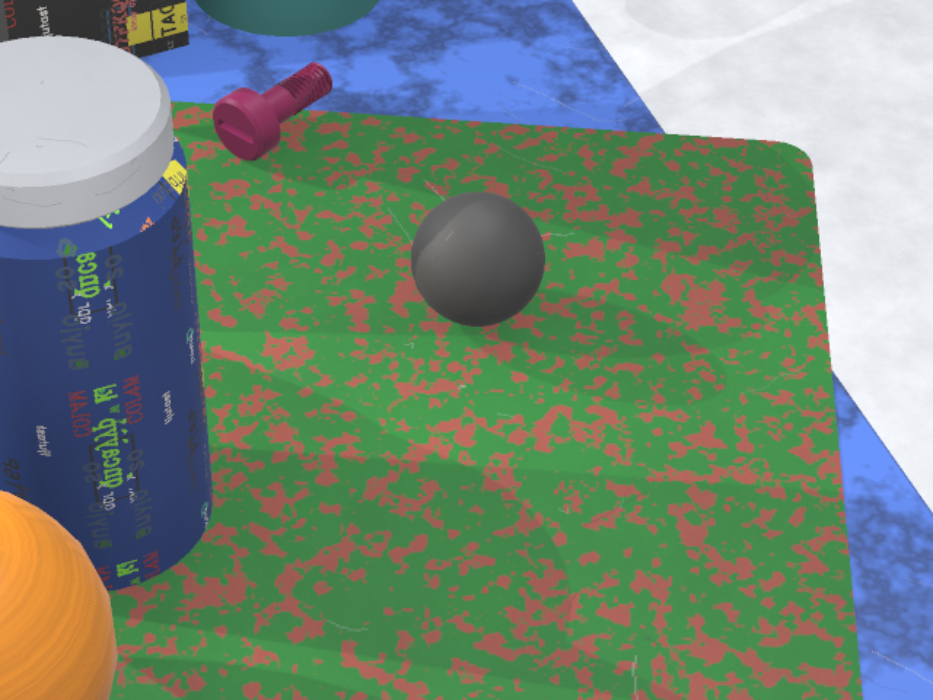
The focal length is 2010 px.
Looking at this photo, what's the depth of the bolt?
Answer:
About 646 mm from the camera.
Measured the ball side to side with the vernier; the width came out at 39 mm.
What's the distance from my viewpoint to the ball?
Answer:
It's 579 mm away.
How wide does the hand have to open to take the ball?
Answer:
39 mm
